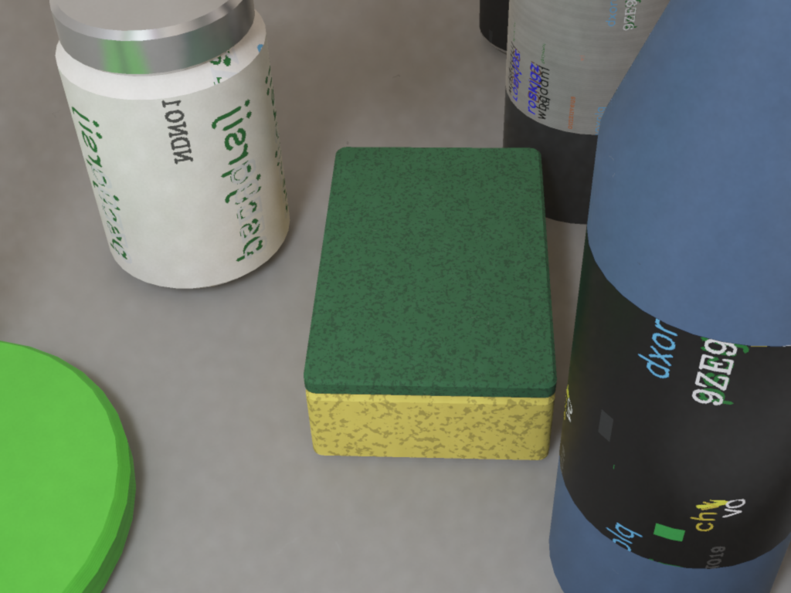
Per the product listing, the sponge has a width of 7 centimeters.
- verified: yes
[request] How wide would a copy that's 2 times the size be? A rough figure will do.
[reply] 14 centimeters
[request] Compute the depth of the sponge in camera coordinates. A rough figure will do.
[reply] 32 centimeters
